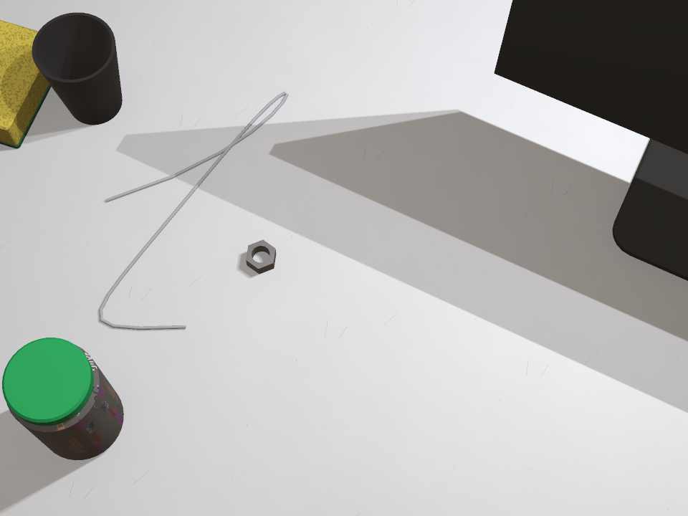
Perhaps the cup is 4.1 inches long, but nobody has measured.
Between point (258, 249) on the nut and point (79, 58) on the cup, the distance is 10.3 inches.
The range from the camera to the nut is 38.9 inches.
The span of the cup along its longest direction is 4.3 inches.
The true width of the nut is 1 inch.
